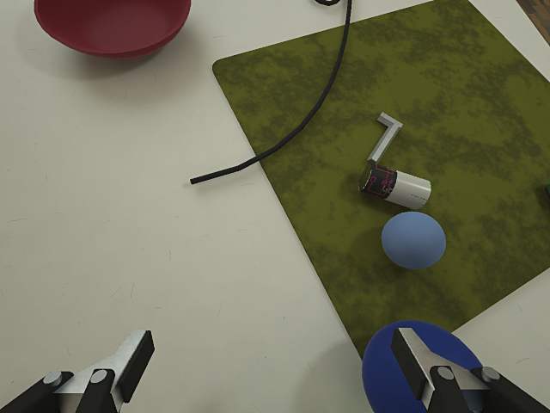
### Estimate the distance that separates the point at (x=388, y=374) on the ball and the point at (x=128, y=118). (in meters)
The distance is about 0.276 m.

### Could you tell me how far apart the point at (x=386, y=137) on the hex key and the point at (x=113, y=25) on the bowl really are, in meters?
Close to 0.298 m.

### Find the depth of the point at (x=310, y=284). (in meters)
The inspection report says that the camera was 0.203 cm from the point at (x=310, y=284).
That 0.203 cm doesn't fit this picture. I'd estimate 0.203 m.

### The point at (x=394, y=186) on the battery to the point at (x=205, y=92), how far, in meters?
It comes to 0.195 m.

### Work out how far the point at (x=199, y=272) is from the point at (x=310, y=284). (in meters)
Roughly 0.085 m.

